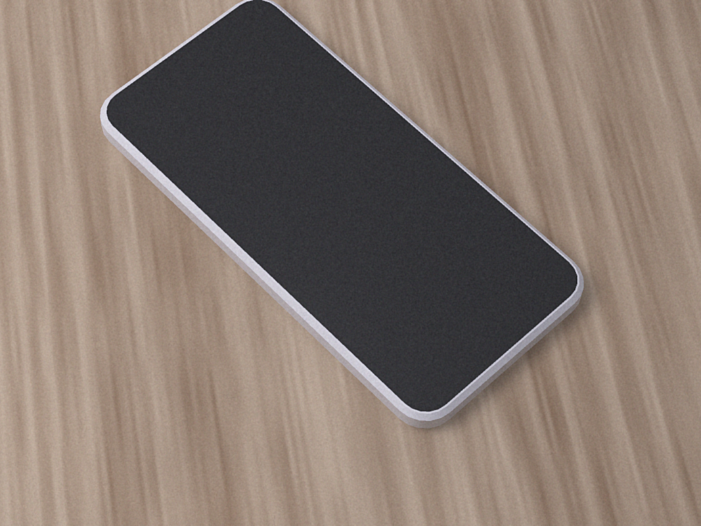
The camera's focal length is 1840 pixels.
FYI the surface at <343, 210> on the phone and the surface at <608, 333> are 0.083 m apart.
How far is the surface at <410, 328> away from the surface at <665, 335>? 0.073 m.
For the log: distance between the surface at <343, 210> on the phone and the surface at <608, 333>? 0.083 m.
